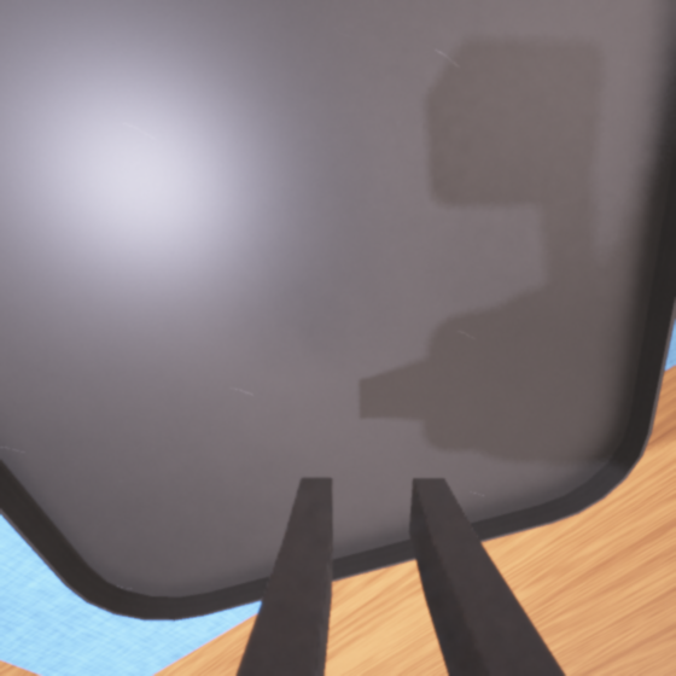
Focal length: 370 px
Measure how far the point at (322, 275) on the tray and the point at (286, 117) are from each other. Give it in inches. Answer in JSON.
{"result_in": 2.1}
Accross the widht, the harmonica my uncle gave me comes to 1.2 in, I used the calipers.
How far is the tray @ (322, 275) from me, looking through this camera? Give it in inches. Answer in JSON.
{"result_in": 5.5}
